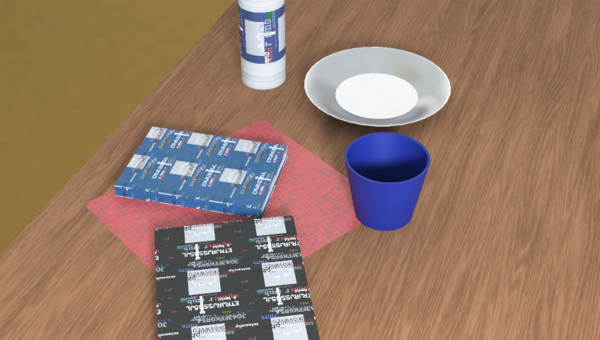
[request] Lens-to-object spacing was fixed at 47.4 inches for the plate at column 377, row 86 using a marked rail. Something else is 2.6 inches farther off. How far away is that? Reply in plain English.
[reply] It works out to 50 inches.
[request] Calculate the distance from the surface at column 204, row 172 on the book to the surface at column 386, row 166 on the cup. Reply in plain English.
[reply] I get 8.3 inches.
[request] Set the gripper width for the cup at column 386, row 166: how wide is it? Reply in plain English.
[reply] 3.2 inches
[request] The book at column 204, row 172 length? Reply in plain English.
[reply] 7 inches end to end.
